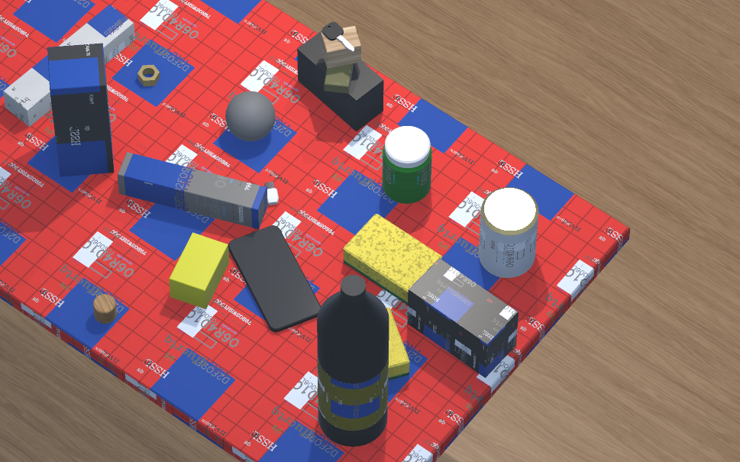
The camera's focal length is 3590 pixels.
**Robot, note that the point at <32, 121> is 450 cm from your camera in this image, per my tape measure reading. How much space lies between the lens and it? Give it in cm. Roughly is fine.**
450 cm

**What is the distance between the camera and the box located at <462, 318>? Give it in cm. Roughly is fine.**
approximately 426 cm

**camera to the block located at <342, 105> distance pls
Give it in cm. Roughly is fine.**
approximately 448 cm

